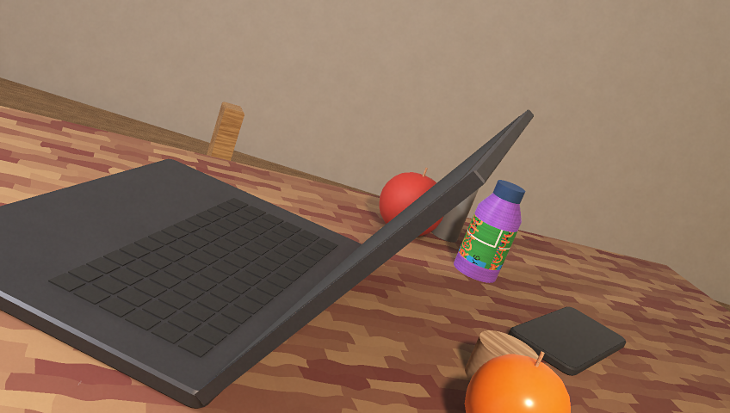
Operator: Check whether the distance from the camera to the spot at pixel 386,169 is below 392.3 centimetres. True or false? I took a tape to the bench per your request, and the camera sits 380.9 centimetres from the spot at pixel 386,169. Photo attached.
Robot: true
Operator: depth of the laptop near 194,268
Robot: 53.5 centimetres
